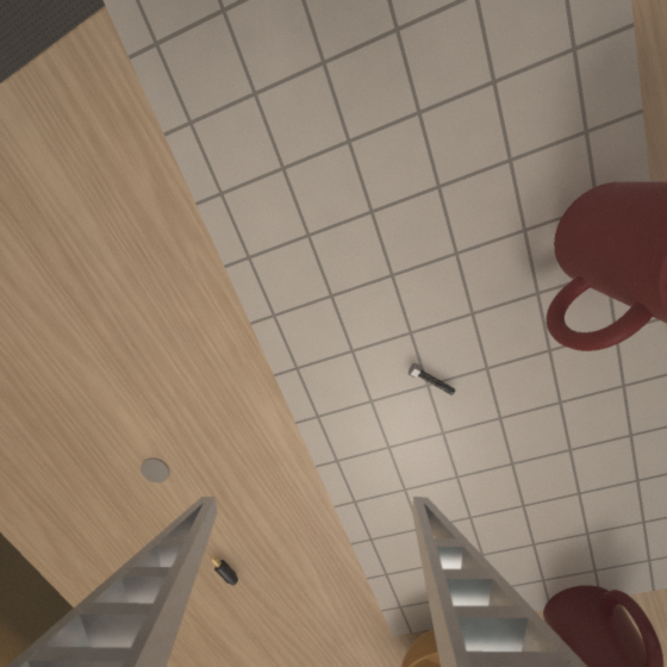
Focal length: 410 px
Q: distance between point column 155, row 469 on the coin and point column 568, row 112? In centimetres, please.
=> 39.8 centimeters.
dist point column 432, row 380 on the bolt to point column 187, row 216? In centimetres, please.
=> 20.7 centimeters.
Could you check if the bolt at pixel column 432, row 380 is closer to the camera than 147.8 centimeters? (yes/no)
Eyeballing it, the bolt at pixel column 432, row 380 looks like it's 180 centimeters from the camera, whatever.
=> Yes.
